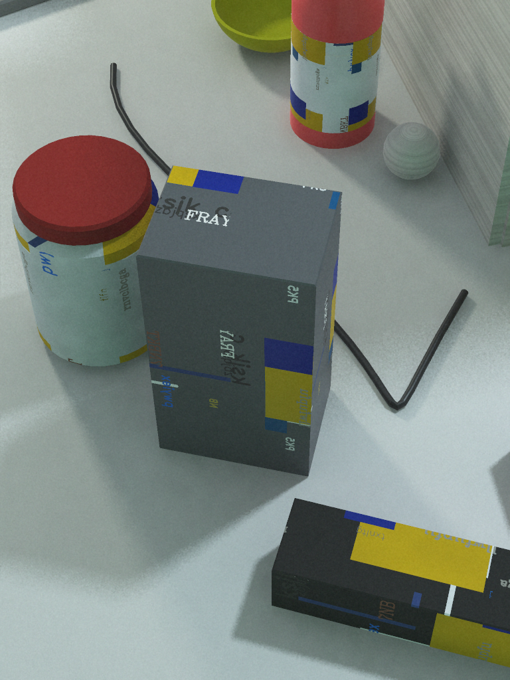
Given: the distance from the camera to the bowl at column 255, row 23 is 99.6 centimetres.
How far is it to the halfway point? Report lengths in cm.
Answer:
49.8 centimetres.
